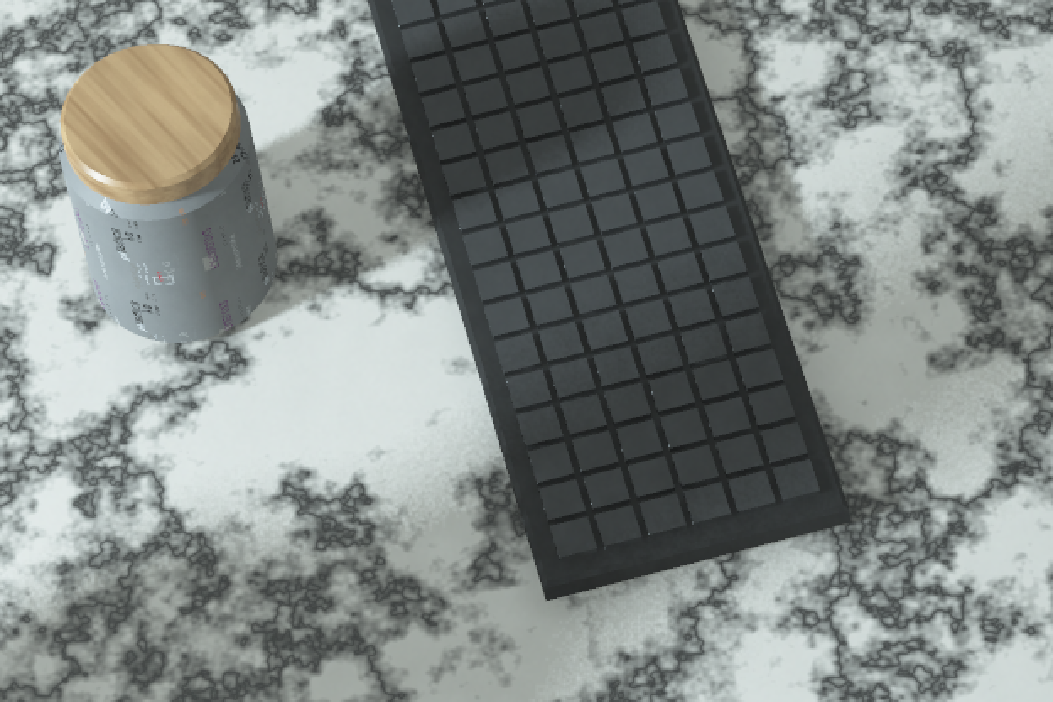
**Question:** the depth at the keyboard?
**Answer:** 2.58 metres.

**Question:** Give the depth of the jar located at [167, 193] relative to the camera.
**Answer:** 2.48 metres.

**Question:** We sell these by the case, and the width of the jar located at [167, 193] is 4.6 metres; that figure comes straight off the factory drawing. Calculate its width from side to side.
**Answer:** Roughly 0.08 metres. The 4.6 metres figure must have the wrong number or unit.

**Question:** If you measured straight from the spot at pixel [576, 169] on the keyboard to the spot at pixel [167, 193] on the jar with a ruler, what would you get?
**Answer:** 0.2 metres.

